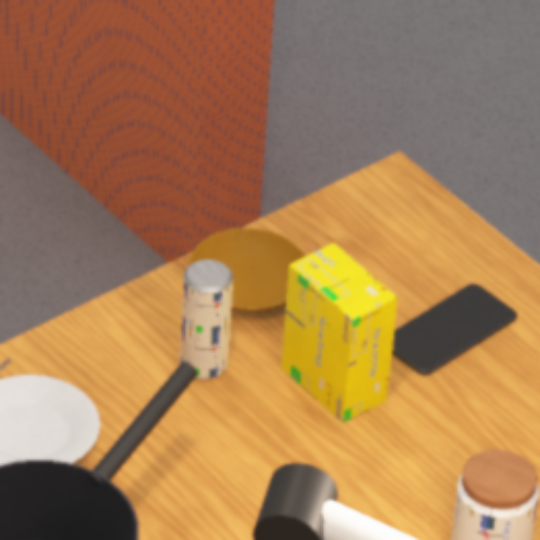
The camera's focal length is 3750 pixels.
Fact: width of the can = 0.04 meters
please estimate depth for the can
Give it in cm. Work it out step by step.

Physical size = 4.0 cm (as stated)
Endpoints: (181, 317), (230, 321)
Apparent size = √((230 - 181)² + (321 - 317)²) = 49 px
Distance = focal length × physical size / apparent size = 3750 × 4.0 / 49 = 306.1 cm
